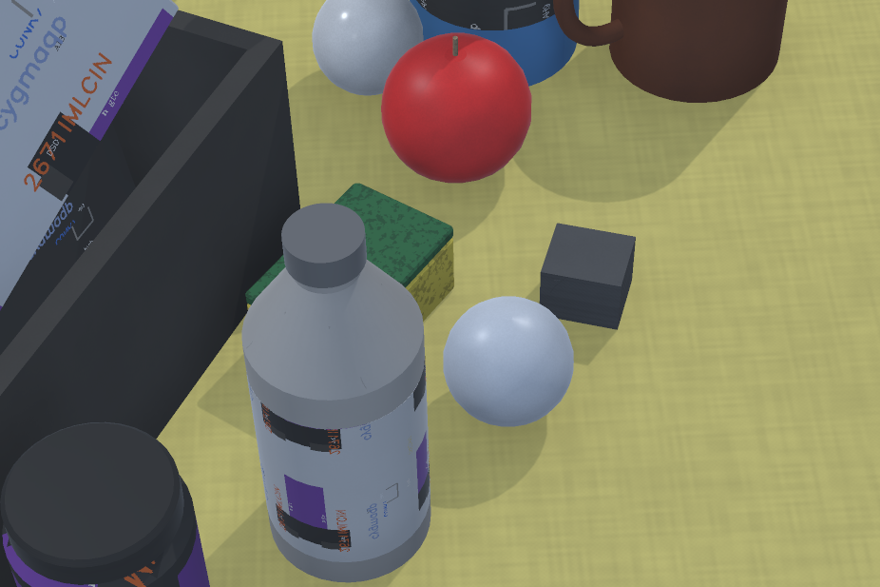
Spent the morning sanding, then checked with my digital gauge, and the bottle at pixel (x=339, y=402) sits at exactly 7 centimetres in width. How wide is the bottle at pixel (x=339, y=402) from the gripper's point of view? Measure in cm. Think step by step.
Physical size = 7.0 cm (given)
No estimate is needed, so the answer is 7.0 cm.
